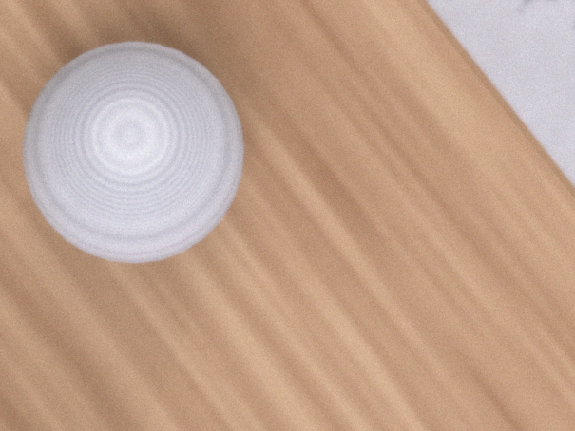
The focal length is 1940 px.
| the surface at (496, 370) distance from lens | 366 millimetres |
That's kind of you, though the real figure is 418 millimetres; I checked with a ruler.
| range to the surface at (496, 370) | 418 millimetres |
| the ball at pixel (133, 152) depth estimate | 374 millimetres |
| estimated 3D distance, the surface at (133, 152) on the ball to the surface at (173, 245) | 24 millimetres |
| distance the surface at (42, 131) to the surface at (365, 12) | 84 millimetres |
